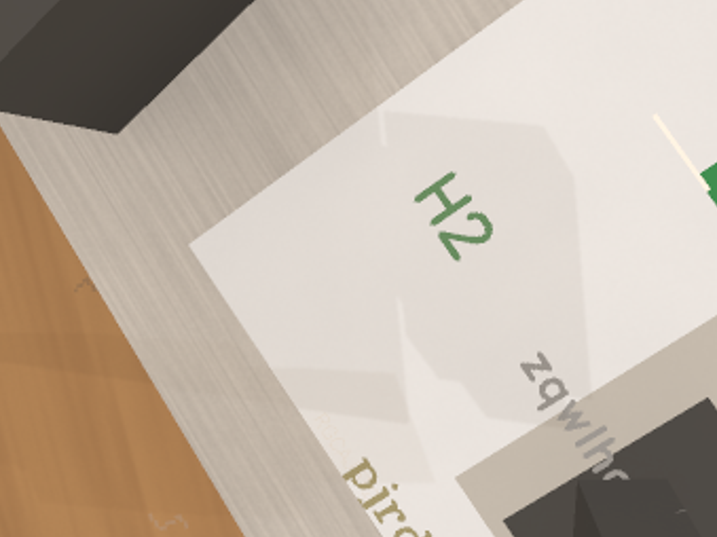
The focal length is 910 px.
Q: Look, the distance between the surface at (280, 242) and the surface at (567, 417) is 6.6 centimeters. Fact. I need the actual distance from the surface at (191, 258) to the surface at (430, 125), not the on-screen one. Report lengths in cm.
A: Straight line: 5.6 cm.
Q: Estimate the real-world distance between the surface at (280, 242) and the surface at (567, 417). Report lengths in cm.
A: Straight line: 6.6 cm.
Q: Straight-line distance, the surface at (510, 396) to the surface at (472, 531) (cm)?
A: I get 2.8 cm.
